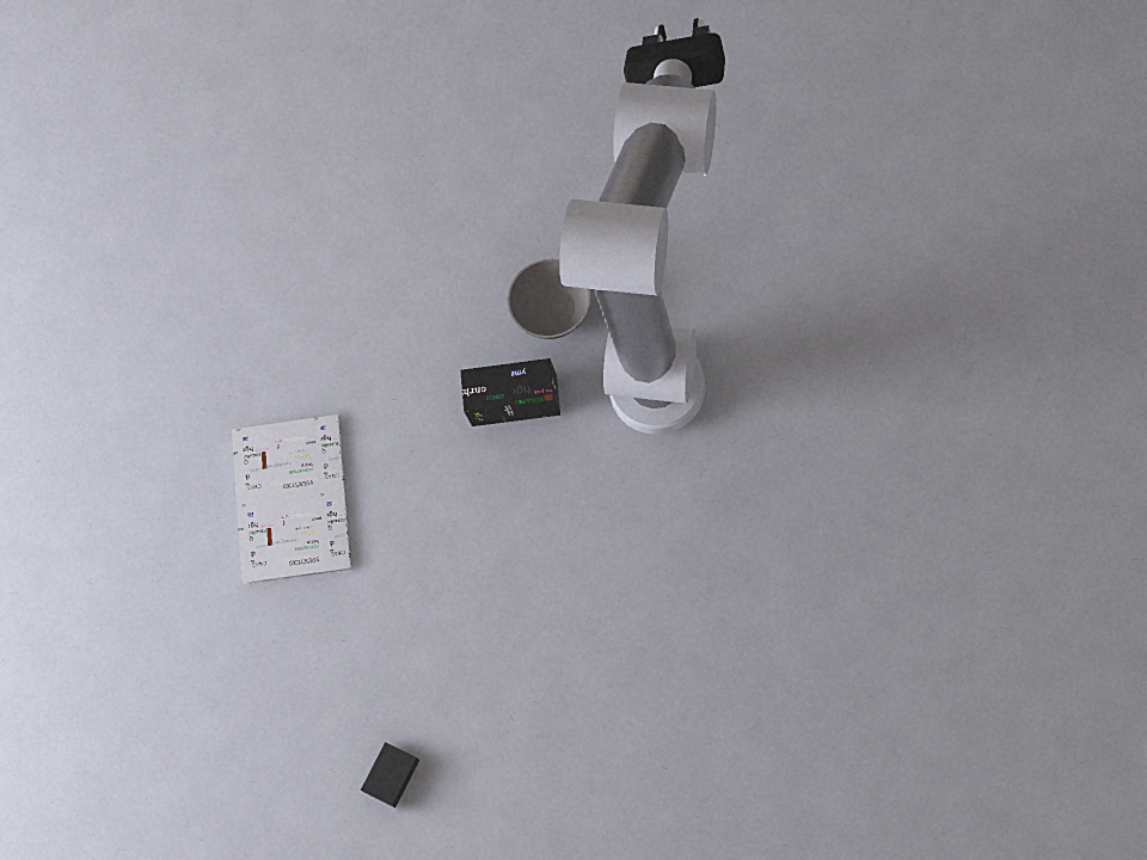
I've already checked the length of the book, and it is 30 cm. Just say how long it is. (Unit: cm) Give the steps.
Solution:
Actual span: about 30.0 cm (given)
So the length is 30.0 cm.
